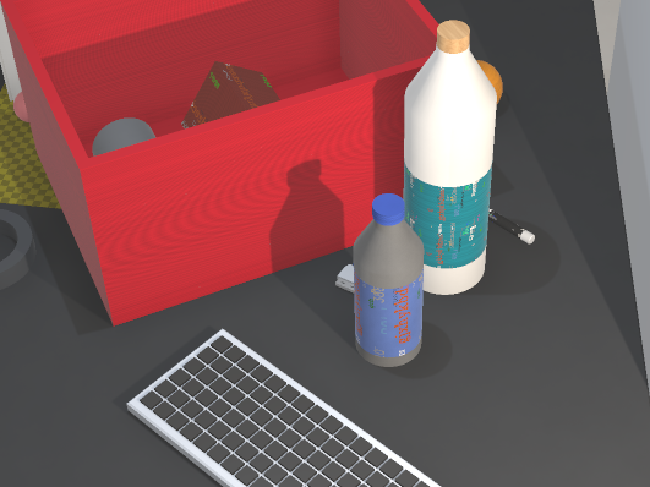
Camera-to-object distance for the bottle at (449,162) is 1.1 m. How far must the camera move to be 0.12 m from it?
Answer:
0.98 m
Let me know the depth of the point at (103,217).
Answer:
~1.11 m
